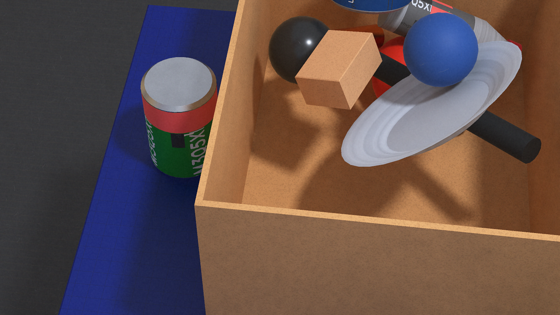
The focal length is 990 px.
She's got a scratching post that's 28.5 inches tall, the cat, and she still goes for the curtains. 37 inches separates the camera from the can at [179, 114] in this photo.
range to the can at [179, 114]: 37 inches
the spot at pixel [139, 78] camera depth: 43.7 inches
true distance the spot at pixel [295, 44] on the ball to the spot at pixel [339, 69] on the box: 2.6 inches
